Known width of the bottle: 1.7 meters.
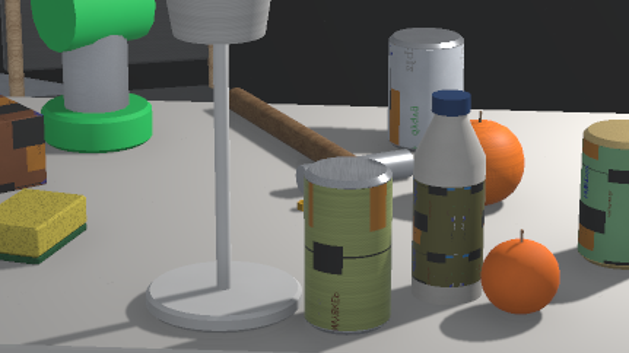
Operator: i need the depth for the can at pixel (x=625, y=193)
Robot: 1.52 meters.
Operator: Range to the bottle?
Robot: 1.44 meters.
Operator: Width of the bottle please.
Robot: Roughly 0.05 meters. The 1.7 meters figure must have the wrong number or unit.
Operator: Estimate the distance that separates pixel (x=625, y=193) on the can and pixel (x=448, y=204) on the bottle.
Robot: 0.17 meters.
